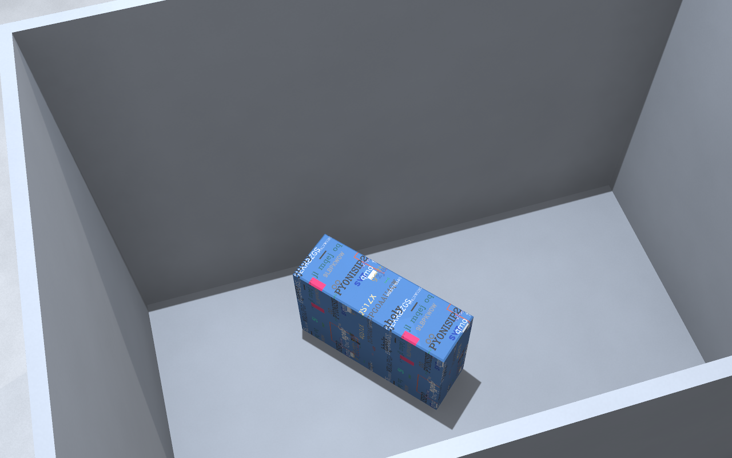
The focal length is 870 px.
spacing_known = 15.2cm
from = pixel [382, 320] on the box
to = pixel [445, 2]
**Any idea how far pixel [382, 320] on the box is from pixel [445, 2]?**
15.2cm

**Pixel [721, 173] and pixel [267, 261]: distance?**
24.5cm

